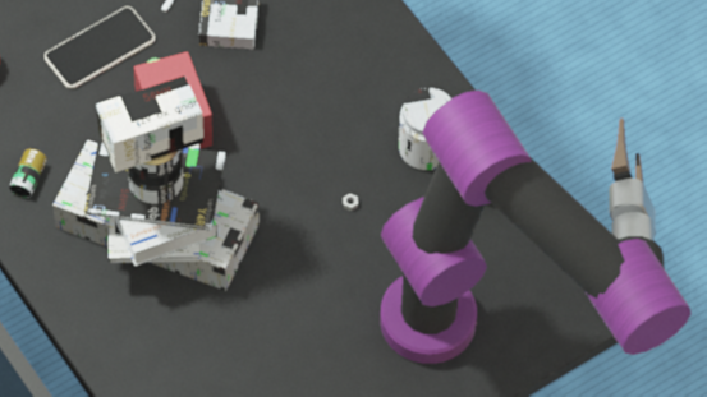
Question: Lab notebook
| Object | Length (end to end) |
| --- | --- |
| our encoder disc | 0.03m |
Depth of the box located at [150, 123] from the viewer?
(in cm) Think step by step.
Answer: Real size ≈ 13.8 cm
Edges: (101, 139), (198, 107)
Size in the image = sqrt((198 - 101)^2 + (139 - 107)^2) = 102 px
Focal length ≈ 3360 px
Depth = focal length * real size / size in the image = 3360 * 13.8 / 102 = 454.6 cm
